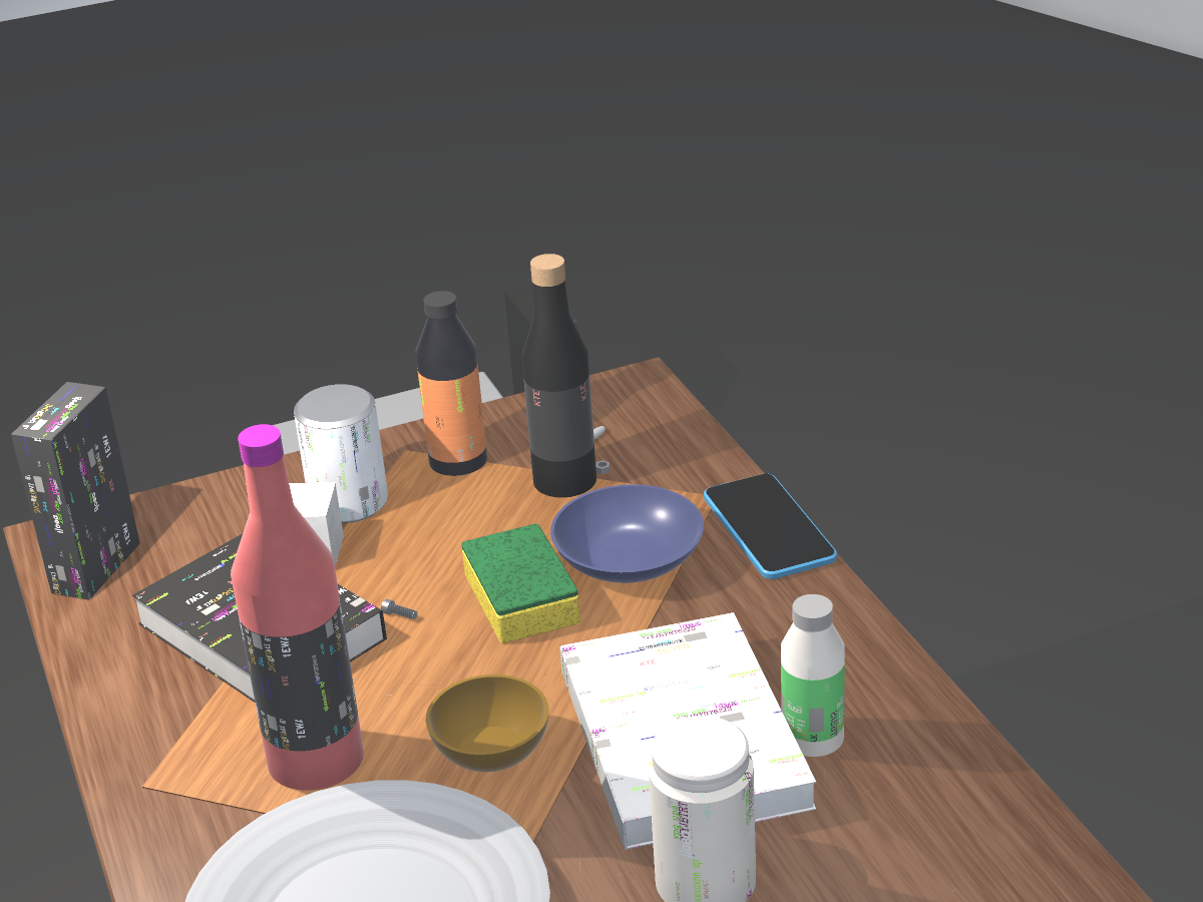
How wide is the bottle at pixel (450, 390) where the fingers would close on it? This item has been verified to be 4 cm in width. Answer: 4 cm.
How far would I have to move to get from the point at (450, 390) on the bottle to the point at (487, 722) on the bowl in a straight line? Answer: Roughly 28 cm.
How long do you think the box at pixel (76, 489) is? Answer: Roughly 13 cm.
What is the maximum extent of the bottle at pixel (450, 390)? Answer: Roughly 13 cm.
